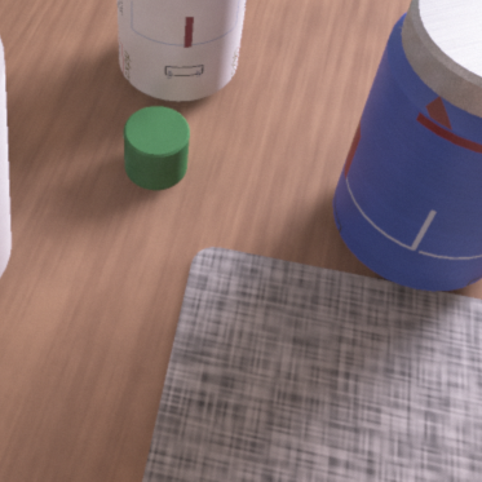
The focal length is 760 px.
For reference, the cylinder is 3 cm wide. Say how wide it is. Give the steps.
Actual size ≈ 3.0 cm (your figure)
No estimate is needed, so the answer is 3.0 cm.
